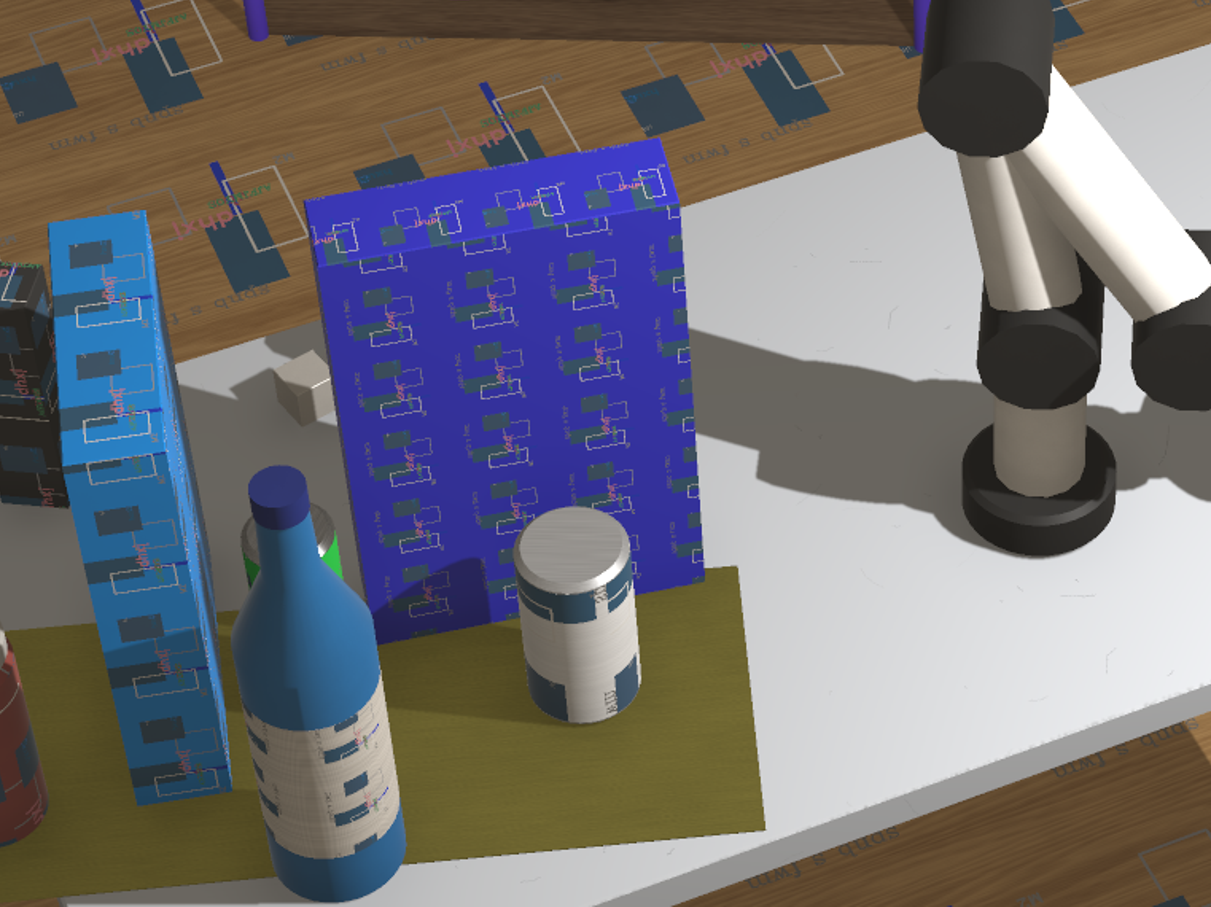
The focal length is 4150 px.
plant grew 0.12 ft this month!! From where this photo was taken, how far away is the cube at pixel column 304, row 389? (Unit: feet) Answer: 8.4 ft.
